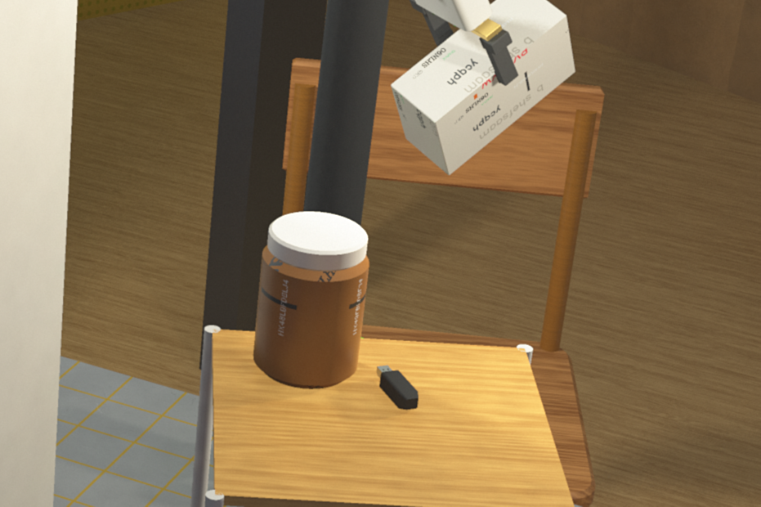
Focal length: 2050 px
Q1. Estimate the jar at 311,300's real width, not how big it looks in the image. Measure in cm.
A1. 7

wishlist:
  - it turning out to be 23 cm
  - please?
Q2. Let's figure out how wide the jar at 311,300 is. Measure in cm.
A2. 7

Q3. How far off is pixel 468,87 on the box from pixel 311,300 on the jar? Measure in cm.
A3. 65

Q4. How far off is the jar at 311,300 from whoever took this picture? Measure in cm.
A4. 134

